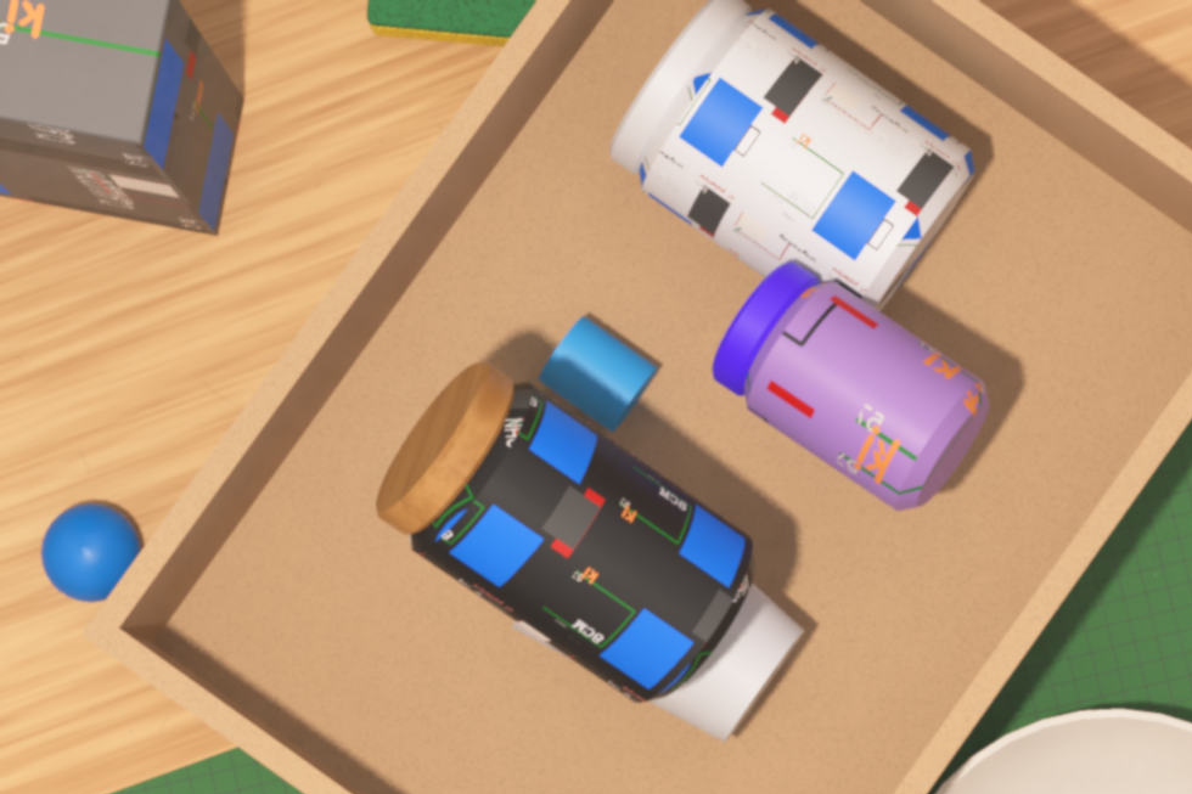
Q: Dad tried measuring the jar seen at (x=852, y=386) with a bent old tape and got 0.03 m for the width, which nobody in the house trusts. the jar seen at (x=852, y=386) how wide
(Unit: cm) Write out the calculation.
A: Distance ≈ 223.3 cm
Opposite edges: (807, 449), (893, 321)
Size in pixels = √((893 − 807)² + (449 − 321)²) = 154 px
Focal length ≈ 5760 px
Physical size = distance × size in pixels ÷ focal length = 223.3 × 154 ÷ 5760 = 6.0 cm
